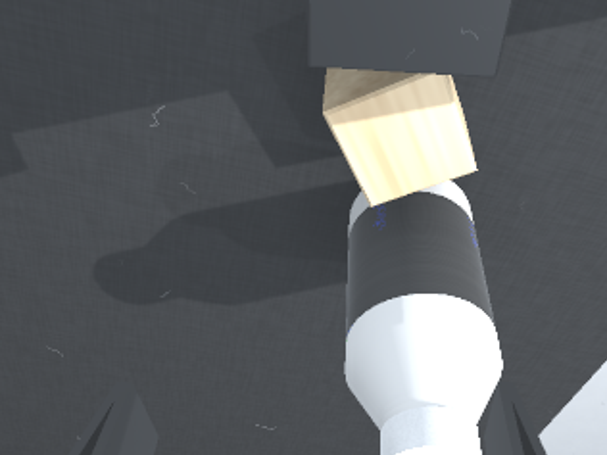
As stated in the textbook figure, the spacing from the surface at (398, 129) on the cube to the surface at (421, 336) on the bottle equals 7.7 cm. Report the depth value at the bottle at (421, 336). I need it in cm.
It's 20.5 cm away.
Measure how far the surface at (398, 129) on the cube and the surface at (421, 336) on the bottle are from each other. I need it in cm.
Using the given value, 7.7 cm.
